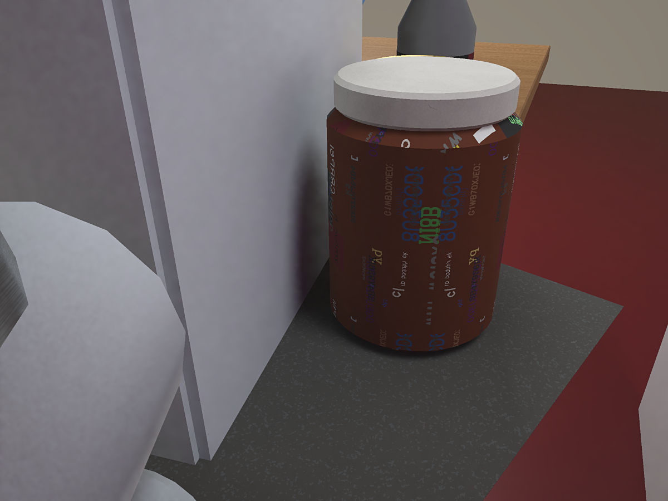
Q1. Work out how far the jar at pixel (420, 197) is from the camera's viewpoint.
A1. 22.5 centimeters

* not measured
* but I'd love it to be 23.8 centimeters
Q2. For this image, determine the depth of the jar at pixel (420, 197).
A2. 22.5 centimeters

